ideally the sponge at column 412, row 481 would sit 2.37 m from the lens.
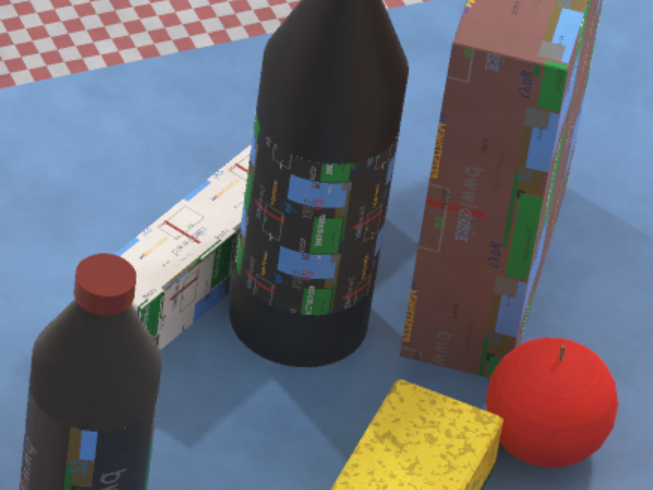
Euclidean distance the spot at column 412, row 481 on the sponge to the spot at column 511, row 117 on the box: 0.19 m
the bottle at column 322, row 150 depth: 2.5 m
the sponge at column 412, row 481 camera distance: 2.51 m
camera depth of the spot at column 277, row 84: 2.49 m
